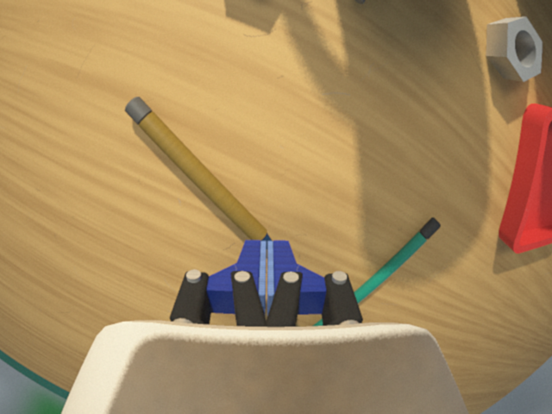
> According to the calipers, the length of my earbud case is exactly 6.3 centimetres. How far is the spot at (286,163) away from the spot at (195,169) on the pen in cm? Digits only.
4.2
